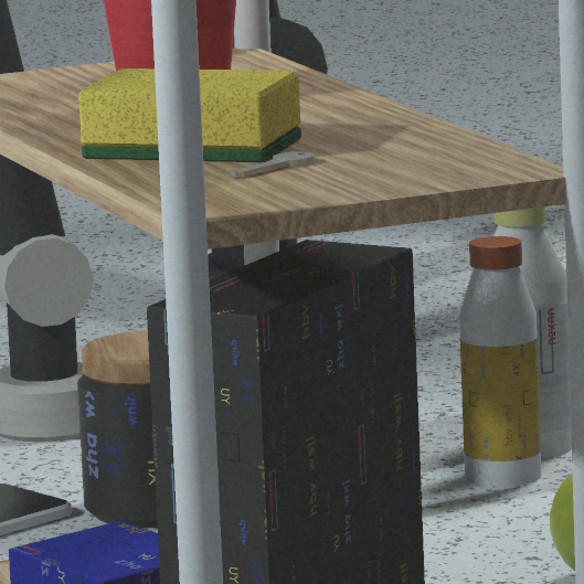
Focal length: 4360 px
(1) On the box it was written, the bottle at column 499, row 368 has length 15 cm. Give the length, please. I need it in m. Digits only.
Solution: 0.15
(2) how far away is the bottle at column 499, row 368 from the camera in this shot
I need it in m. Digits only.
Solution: 2.59
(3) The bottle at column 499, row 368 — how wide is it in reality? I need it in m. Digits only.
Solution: 0.05
